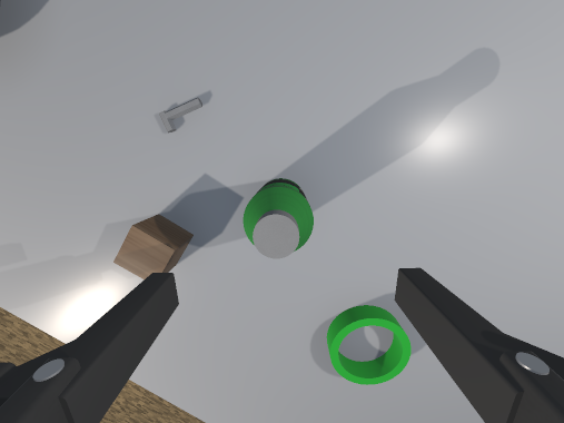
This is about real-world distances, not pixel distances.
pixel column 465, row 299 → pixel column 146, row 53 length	0.451 m
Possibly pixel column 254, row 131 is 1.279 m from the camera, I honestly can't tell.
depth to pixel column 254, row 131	0.241 m
